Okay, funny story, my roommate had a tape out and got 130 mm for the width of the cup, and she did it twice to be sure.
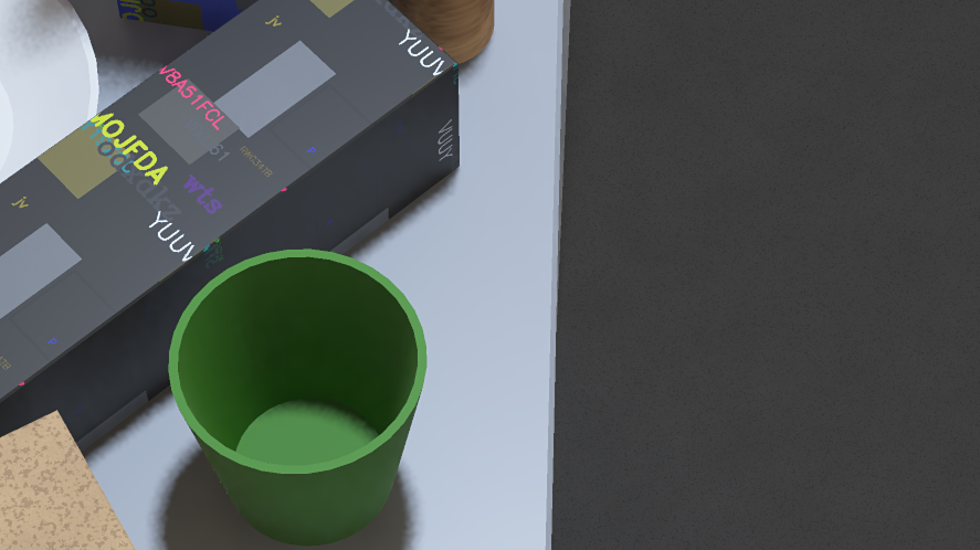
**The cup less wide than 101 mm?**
No.

